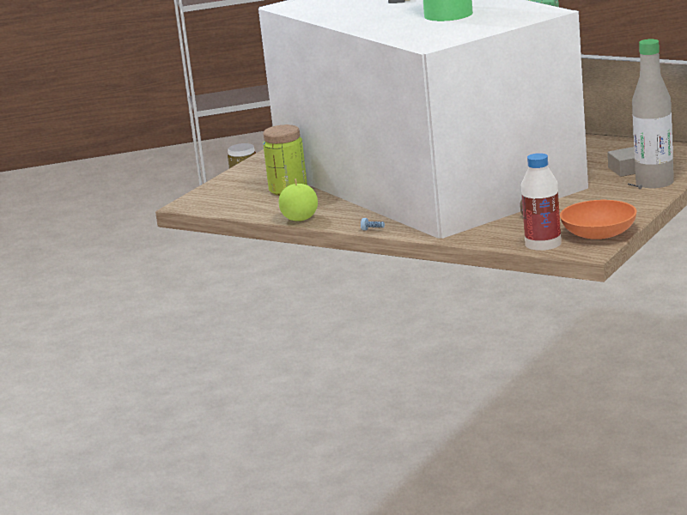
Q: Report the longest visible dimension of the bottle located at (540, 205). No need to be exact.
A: 14 cm
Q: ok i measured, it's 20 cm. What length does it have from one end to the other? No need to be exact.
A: 20 cm
